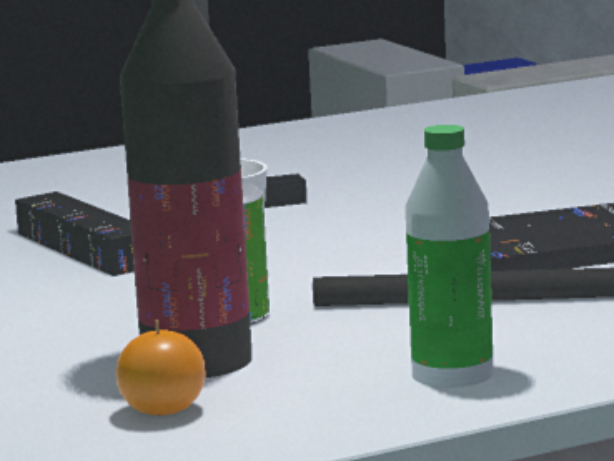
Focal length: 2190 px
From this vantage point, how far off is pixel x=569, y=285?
6 ft.

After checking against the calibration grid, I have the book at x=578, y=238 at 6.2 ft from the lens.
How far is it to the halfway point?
3.1 ft.

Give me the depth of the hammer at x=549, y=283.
5.8 ft.

